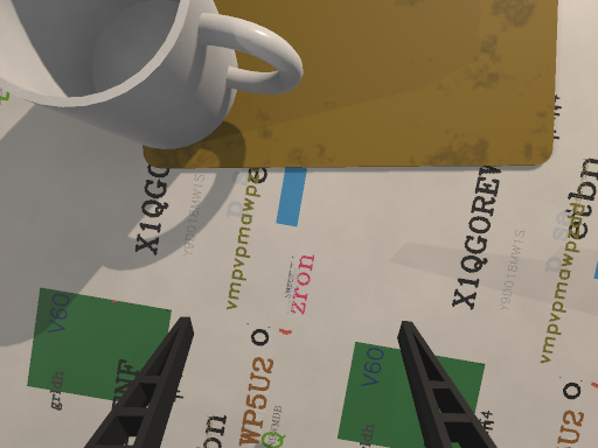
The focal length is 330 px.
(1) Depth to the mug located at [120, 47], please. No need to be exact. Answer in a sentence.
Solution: It's about 18 cm away.
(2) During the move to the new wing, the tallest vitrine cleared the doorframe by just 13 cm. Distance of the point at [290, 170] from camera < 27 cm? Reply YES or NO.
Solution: YES
